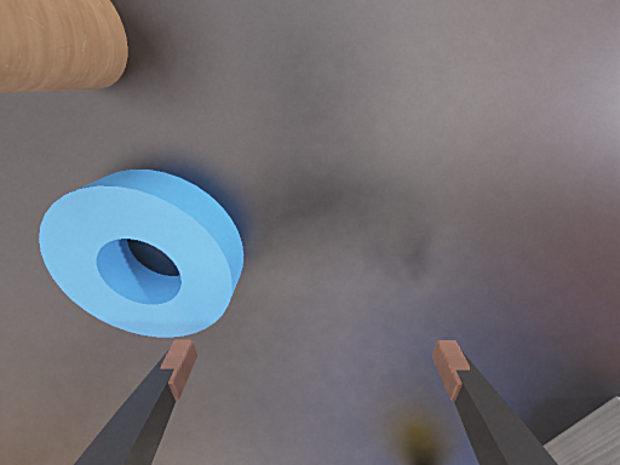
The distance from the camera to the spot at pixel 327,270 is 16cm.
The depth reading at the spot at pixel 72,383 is 22.2cm.
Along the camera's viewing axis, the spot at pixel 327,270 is 16cm out.
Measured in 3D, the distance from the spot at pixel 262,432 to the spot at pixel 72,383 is 16.5cm.
